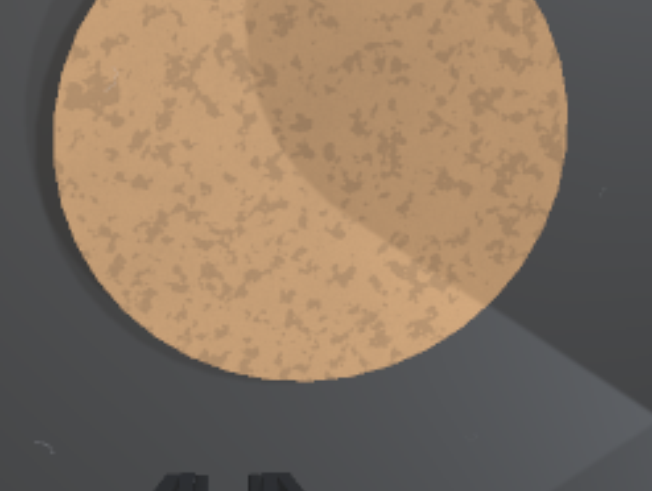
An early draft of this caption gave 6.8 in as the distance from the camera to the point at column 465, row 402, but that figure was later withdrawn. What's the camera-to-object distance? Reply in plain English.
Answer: The camera is separated from the point at column 465, row 402 by 8 in.
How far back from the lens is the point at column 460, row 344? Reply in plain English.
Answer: Along the camera's viewing axis, the point at column 460, row 344 is 7.8 in out.
